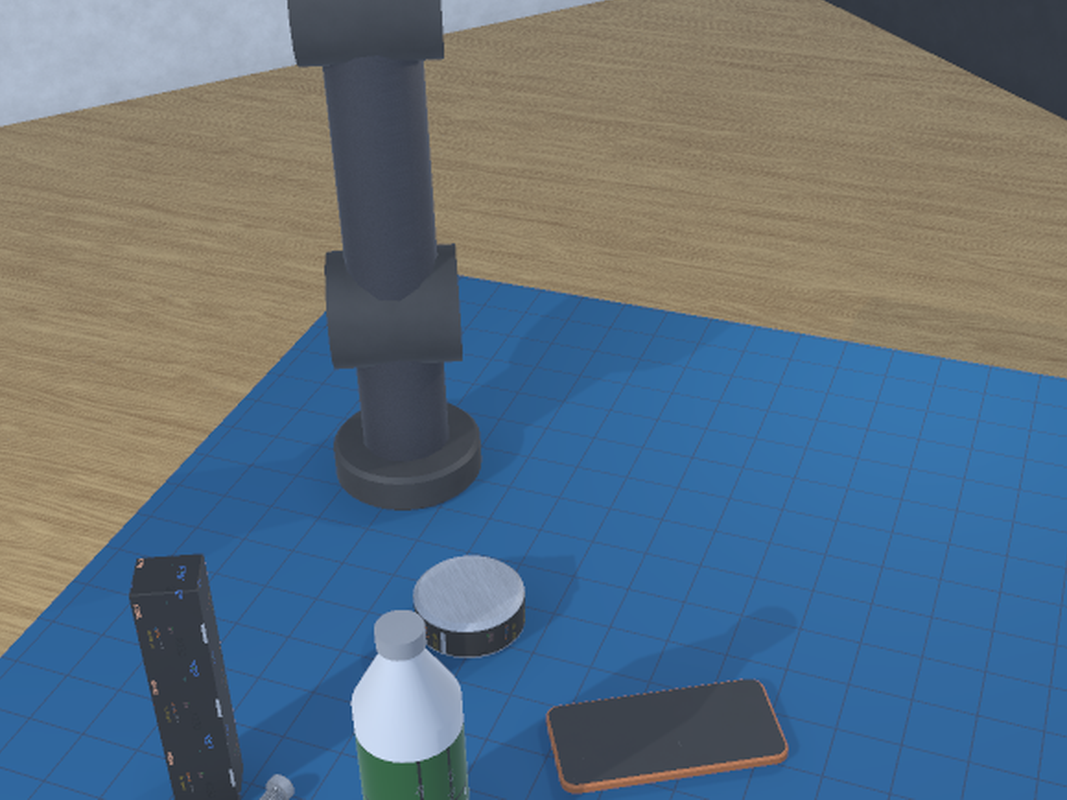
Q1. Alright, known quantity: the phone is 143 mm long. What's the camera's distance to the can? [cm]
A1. Approx. 102.8 centimetres

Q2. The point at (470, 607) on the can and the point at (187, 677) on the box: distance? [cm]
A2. Approx. 22.3 centimetres

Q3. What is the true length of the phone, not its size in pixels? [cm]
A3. 14.3 centimetres

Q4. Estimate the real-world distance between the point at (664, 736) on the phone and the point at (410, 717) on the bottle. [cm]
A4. Approx. 21.4 centimetres

